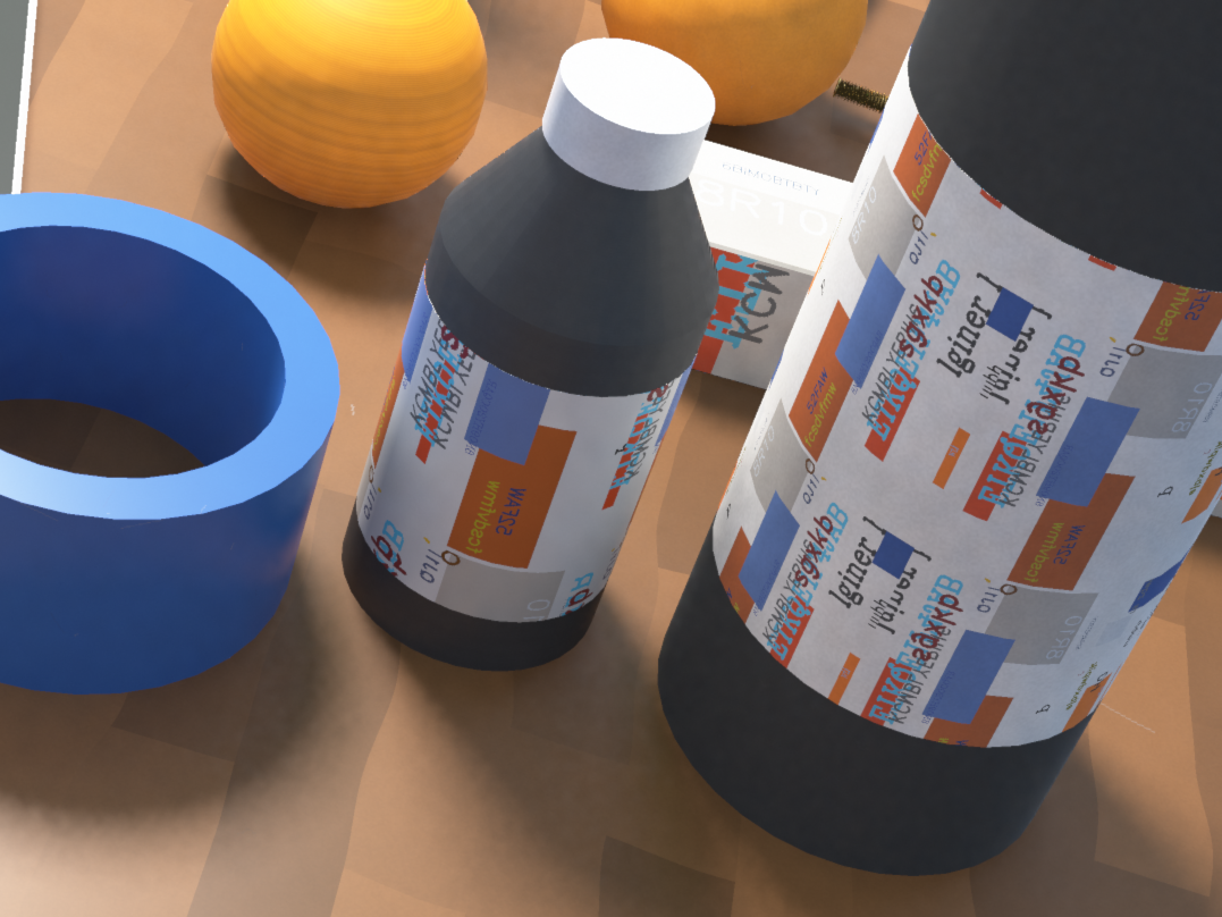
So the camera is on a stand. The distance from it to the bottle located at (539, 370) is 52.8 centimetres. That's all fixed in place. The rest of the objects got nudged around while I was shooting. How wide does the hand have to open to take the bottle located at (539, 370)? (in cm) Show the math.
Depth = 52.8 cm (given)
Endpoints: (412, 309), (679, 398)
Span in pixels = √((679 − 412)² + (398 − 309)²) = 281 px
Focal length ≈ 2690 px
Actual span = depth × span in pixels / focal length = 52.8 × 281 / 2690 = 5.5 cm
